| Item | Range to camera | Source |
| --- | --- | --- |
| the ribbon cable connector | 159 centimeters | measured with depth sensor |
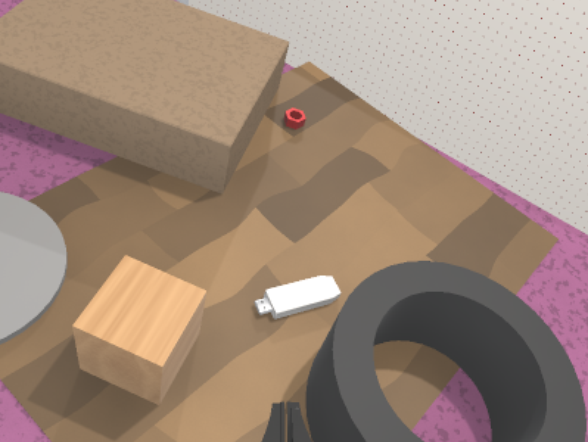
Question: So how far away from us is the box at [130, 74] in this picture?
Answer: 32.2 centimeters

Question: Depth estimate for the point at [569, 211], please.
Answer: 75.1 centimeters

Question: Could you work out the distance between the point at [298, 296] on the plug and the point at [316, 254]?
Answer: 3.7 centimeters

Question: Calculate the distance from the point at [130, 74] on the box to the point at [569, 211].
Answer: 63.2 centimeters

